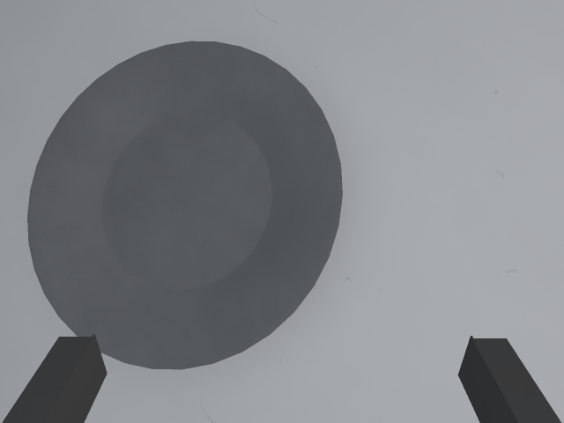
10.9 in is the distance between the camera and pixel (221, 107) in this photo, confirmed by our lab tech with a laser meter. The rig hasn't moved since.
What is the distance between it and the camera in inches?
Depth: 10.9 in.
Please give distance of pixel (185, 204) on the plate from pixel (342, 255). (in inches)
4.4 in
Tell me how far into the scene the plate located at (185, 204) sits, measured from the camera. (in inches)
10.6 in.
